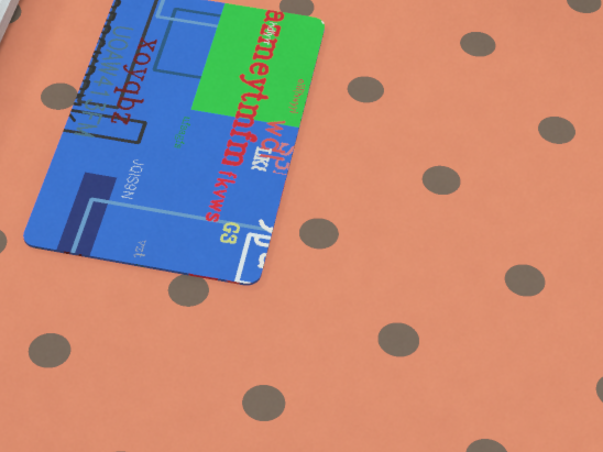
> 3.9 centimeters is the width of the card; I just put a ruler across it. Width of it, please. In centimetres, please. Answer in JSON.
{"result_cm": 3.9}
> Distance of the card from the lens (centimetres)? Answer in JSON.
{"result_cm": 26}
